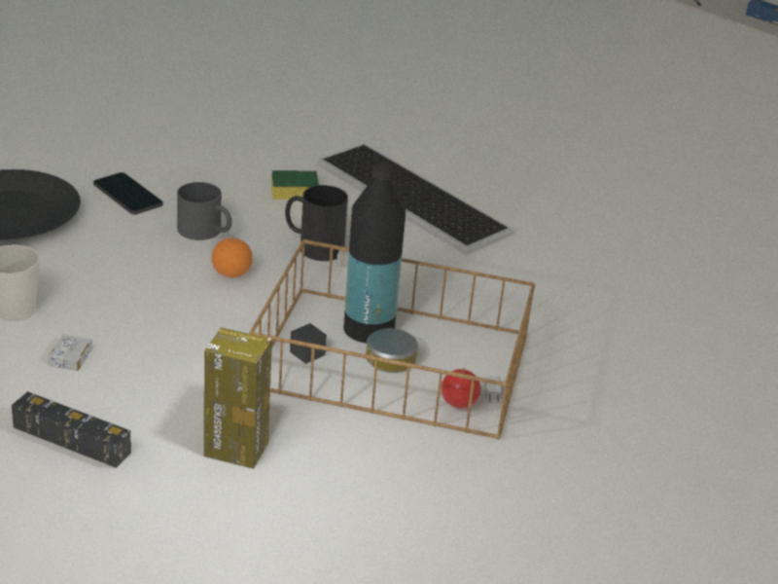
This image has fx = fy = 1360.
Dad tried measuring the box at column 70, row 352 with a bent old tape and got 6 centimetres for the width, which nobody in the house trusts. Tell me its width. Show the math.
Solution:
Depth ≈ 216.8 cm
Endpoints: (53, 349), (87, 355)
Apparent span = √((87 - 53)² + (355 - 349)²) = 35 px
True span = depth · apparent span / focal length = 216.8 · 35 / 1360 = 5.6 cm
